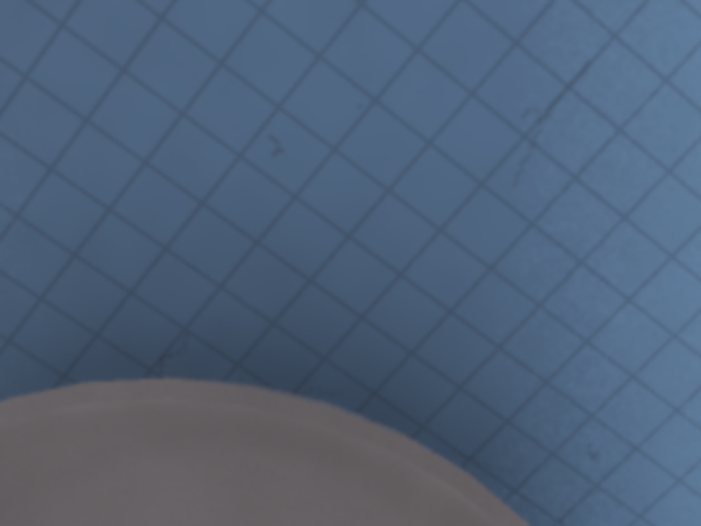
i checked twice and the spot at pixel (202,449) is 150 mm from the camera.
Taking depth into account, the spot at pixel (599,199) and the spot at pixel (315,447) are 48 mm apart.
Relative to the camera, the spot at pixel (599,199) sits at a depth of 131 mm.
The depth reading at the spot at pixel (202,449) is 150 mm.
